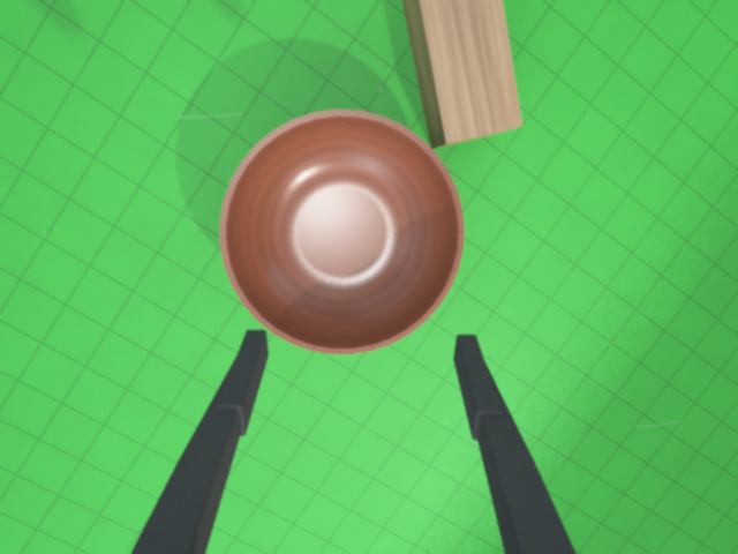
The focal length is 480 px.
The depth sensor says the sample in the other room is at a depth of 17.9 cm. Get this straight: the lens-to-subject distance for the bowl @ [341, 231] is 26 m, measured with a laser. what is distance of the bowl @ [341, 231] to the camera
That 26 m doesn't fit this picture. I'd estimate 26 cm.
